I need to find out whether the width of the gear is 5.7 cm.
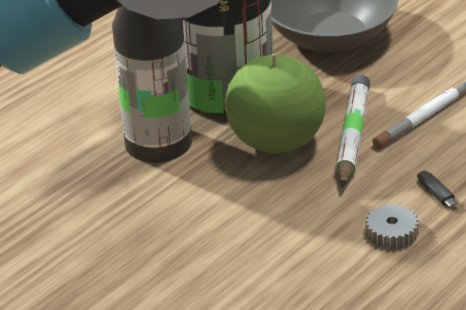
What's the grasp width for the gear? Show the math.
Depth ≈ 111.5 cm
Endpoints: (365, 226), (418, 226)
Span in pixels = 418 - 365 = 53 px
Focal length ≈ 1560 px
Physical span = depth * span in pixels / focal length = 111.5 * 53 / 1560 = 3.8 cm
